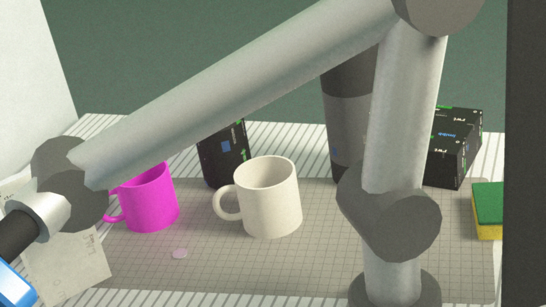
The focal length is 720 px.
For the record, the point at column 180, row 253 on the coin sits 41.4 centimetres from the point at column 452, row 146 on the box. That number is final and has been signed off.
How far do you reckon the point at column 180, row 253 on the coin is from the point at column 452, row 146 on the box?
41.4 centimetres.
